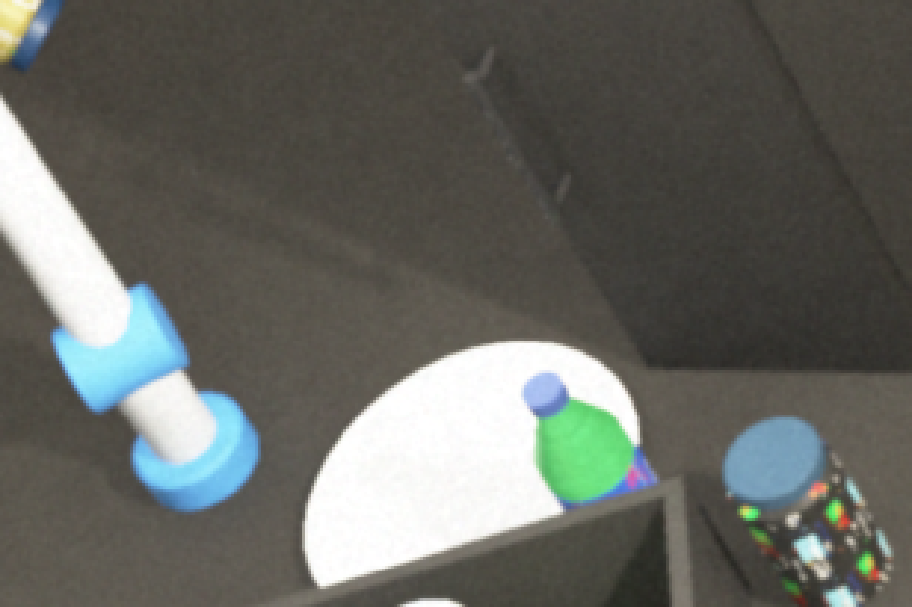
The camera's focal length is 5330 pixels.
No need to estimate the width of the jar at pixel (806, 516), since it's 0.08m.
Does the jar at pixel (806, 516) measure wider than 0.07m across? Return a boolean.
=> true
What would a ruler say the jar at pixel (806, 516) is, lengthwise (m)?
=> 0.16
